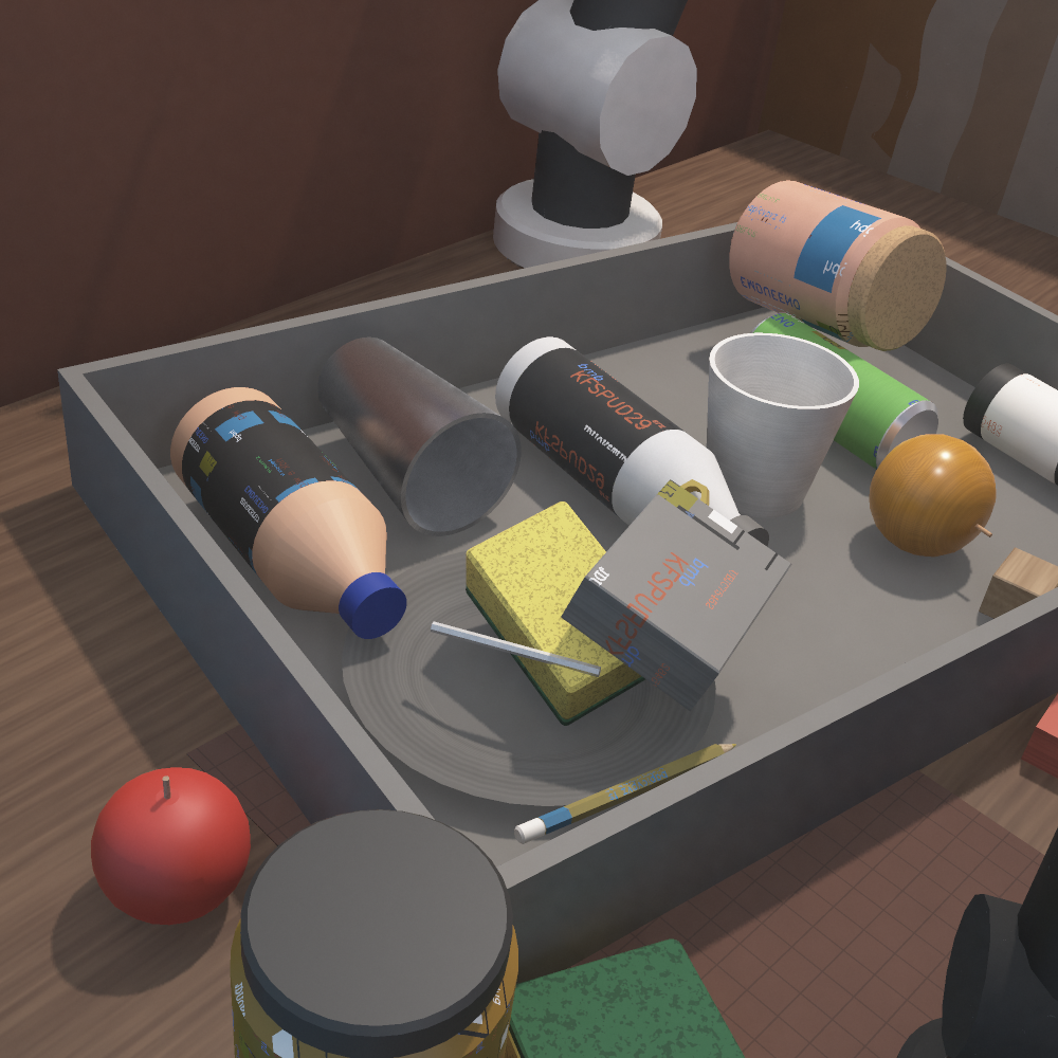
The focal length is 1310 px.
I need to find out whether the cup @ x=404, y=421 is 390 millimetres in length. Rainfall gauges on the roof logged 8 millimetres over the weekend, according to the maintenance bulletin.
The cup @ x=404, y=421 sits 699 millimetres from the camera.
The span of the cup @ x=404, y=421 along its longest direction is 127 millimetres.
